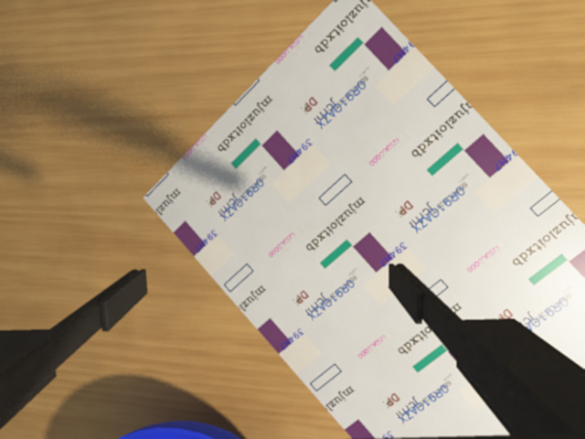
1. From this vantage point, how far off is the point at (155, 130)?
~0.295 meters
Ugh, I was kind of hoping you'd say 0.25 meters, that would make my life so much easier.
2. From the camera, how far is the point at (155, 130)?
~0.295 meters
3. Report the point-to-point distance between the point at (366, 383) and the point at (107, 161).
~0.252 meters
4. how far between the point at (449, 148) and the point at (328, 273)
~0.116 meters
